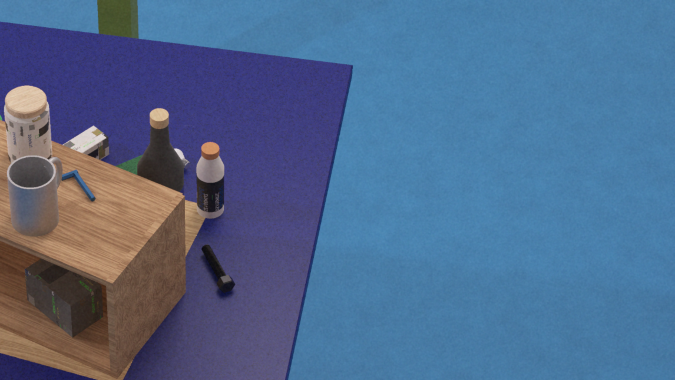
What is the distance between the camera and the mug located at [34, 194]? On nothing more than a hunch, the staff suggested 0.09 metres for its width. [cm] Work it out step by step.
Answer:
Real span: about 7.4 cm
Edges: (9, 196), (57, 196)
Apparent span = 57 - 9 = 48 px
Focal length: about 2180 px
Distance = focal length * real span / apparent span = 2180 * 7.4 / 48 = 336.1 cm
